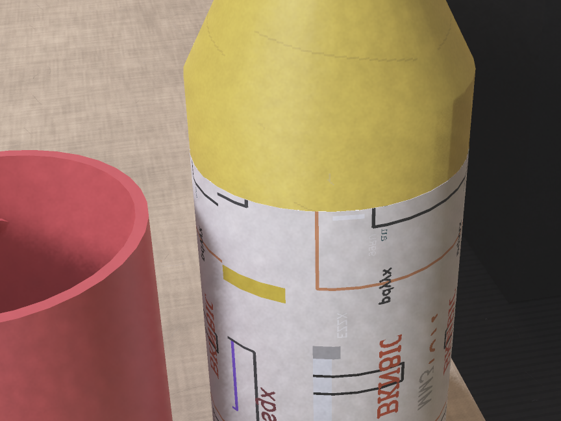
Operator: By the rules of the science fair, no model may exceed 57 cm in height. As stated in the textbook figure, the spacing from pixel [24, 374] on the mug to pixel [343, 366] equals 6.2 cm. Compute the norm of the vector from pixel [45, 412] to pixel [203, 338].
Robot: 13.3 cm
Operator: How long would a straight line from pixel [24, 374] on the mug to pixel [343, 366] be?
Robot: 6.2 cm
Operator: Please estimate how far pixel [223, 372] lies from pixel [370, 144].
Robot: 6.7 cm
